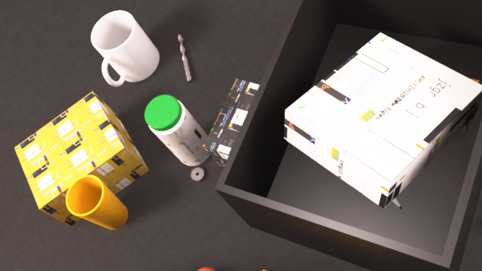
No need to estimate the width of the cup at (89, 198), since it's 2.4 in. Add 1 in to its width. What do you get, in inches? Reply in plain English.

That would be 3.4 in.

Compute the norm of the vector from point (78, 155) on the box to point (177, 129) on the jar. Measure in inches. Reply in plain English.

I get 7.5 in.

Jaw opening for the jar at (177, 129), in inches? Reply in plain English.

2.3 in

